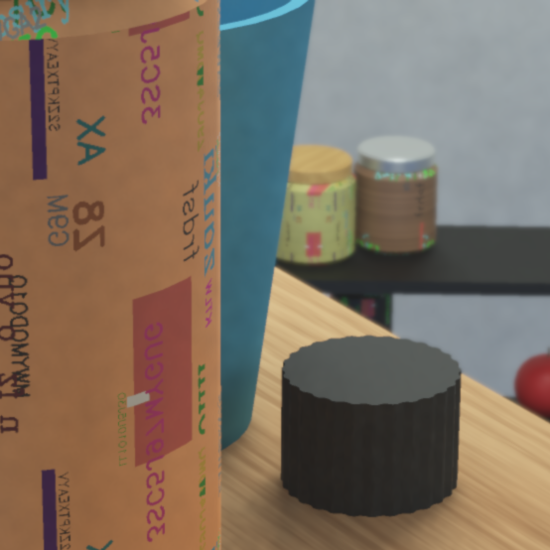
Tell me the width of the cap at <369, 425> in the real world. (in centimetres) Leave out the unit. 3.6
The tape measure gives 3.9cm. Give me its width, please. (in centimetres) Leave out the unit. 3.9
